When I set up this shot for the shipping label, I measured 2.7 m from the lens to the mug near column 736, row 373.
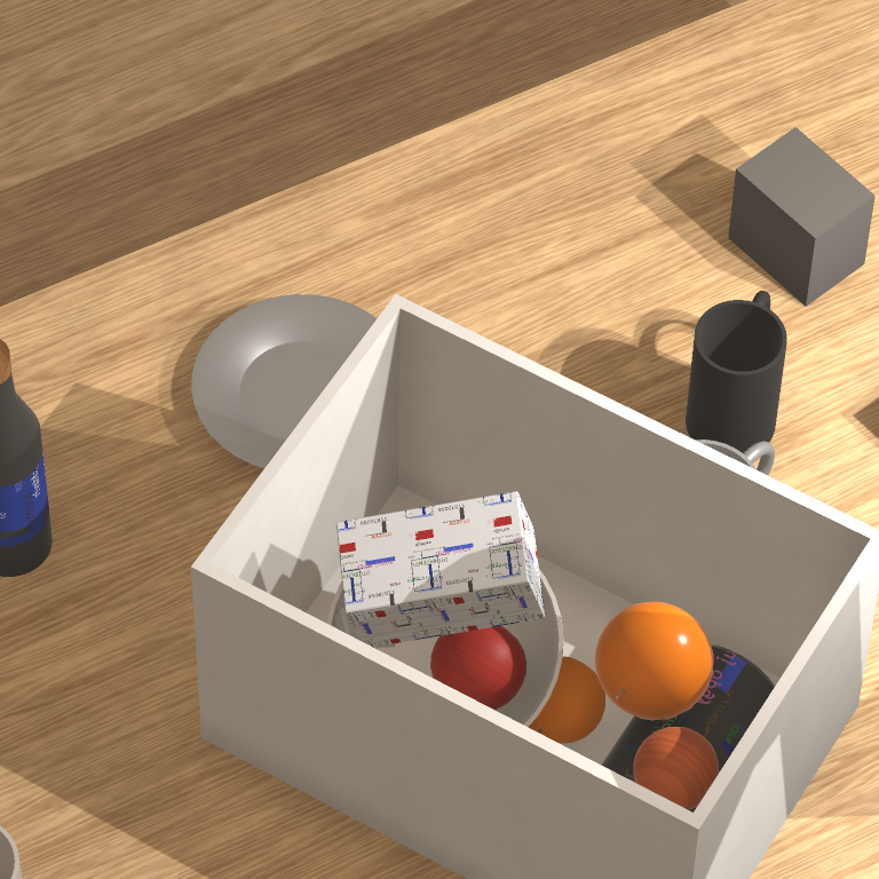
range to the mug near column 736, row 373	2.7 m
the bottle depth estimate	2.62 m
